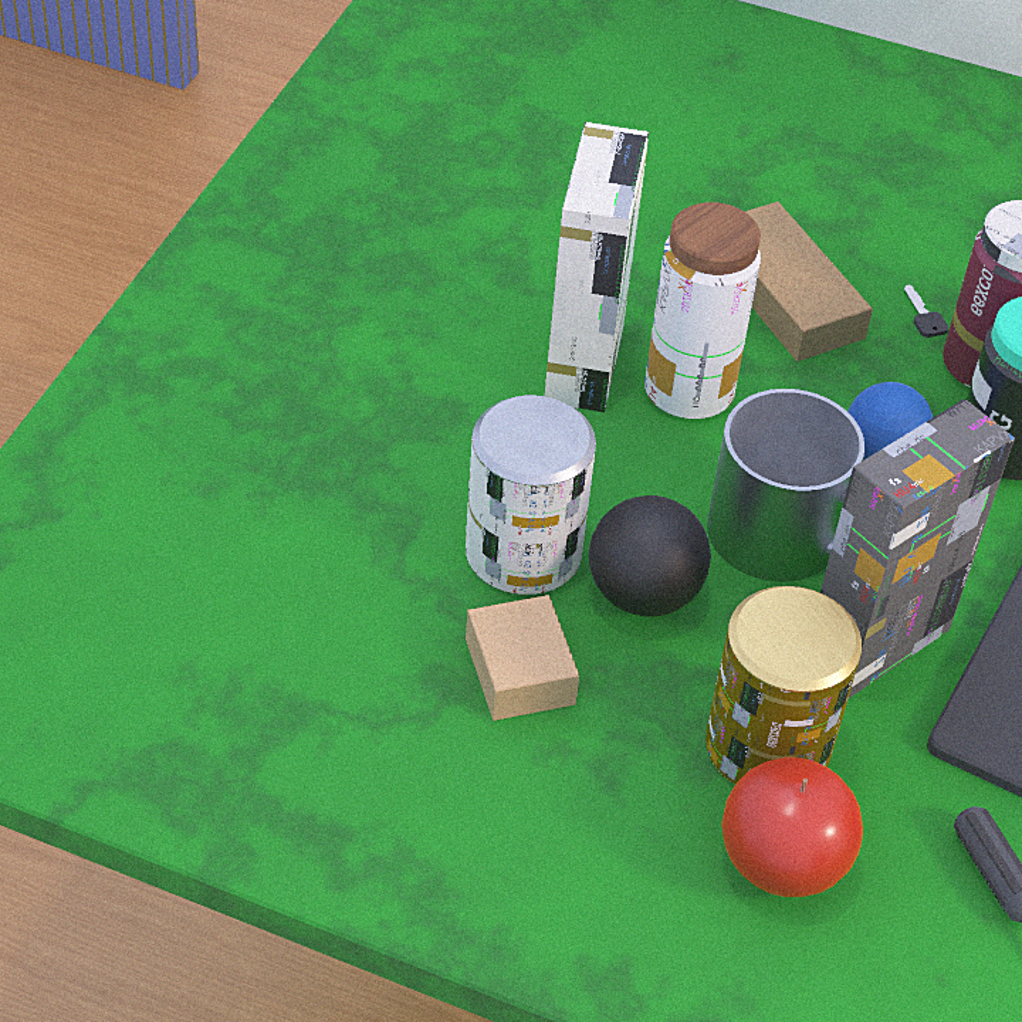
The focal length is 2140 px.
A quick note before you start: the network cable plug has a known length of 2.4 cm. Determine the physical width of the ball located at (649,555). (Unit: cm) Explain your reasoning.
Depth ≈ 128.8 cm
Edges: (589, 555), (710, 555)
Size in pixels = 710 − 589 = 121 px
Physical size = depth × size in pixels / focal length = 128.8 × 121 / 2140 = 7.3 cm
